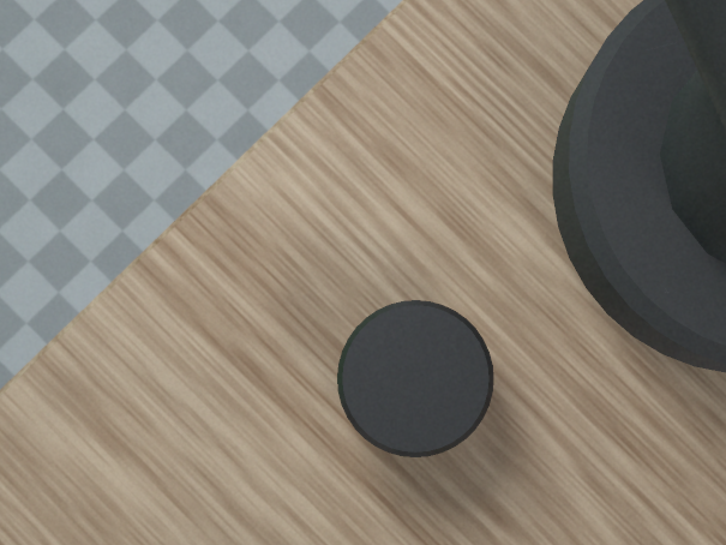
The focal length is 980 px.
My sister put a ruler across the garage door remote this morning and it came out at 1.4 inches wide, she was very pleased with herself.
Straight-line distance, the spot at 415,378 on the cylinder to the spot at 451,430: 0.6 inches.
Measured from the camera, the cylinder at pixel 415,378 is 9.9 inches away.
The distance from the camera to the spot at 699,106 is 8.5 inches.
